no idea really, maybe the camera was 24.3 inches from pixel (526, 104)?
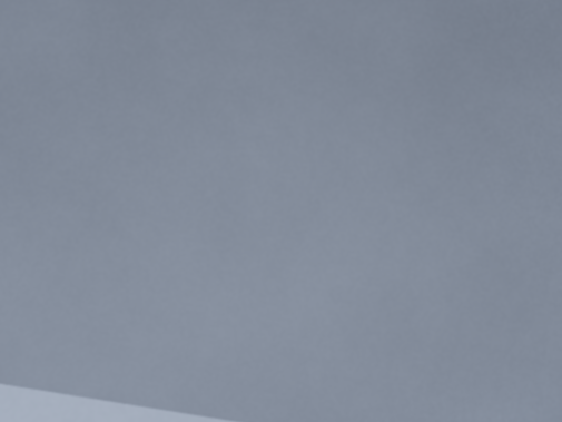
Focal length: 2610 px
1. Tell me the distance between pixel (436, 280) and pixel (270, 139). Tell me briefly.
Measured in 3D, the distance from pixel (436, 280) to pixel (270, 139) is 1.5 inches.
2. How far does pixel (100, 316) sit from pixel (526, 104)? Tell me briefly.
Going straight from pixel (526, 104) to pixel (100, 316) covers 3.3 inches.
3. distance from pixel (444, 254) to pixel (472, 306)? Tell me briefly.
Measured in 3D, the distance from pixel (444, 254) to pixel (472, 306) is 0.4 inches.
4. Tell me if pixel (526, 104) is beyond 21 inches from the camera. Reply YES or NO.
NO.
